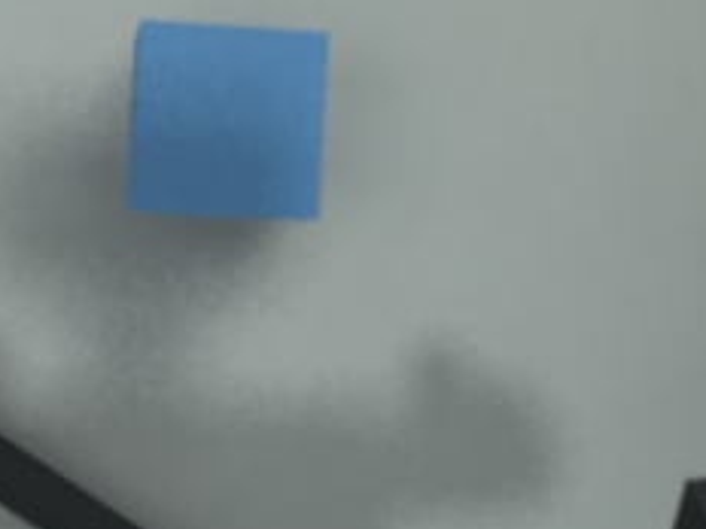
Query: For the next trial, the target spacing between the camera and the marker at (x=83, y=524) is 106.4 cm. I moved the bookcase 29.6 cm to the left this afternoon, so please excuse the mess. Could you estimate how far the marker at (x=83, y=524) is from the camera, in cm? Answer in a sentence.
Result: That's 25.3 cm.
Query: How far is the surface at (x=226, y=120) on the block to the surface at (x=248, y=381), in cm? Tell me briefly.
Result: Estimated: 7.3 cm.
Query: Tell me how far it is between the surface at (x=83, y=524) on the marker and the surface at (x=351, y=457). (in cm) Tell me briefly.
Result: Somewhere around 6.8 cm.
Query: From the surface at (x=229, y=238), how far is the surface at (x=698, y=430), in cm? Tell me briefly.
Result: Straight line: 13 cm.
